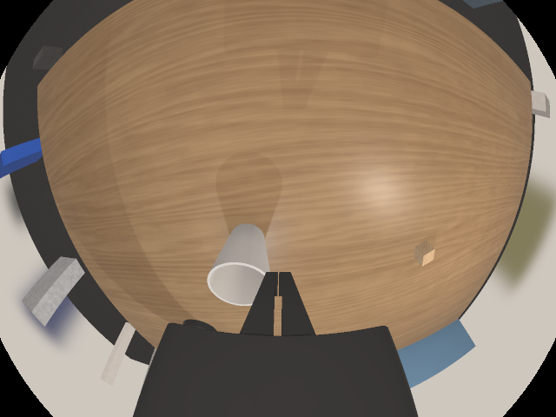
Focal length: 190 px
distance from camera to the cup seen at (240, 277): 230 mm
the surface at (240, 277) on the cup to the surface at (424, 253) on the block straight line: 318 mm
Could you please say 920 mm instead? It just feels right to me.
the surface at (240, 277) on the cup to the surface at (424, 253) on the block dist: 318 mm
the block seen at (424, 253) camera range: 270 mm
